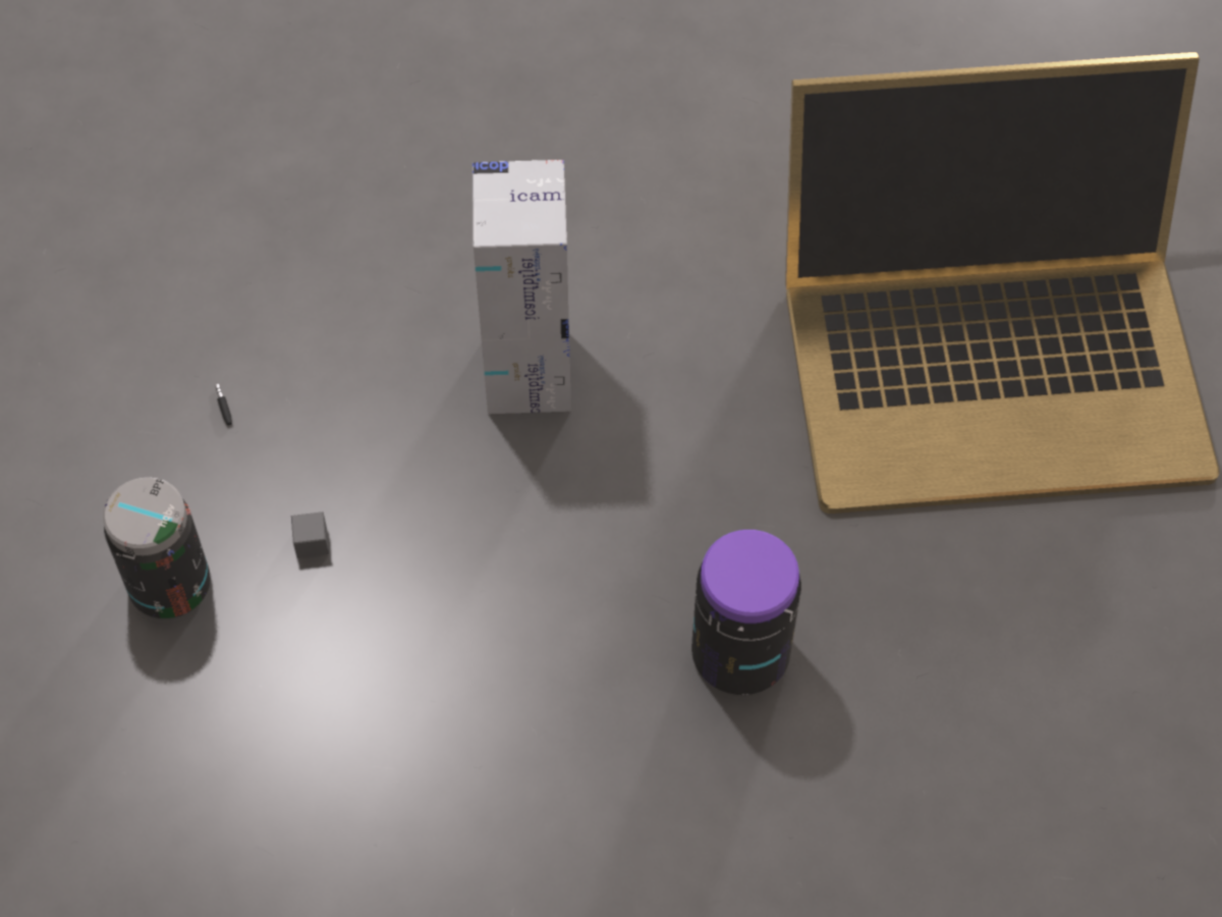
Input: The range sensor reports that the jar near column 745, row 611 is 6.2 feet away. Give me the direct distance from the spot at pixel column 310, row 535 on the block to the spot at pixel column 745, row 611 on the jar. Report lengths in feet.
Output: approximately 1.5 feet
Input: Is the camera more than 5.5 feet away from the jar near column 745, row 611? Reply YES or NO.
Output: YES
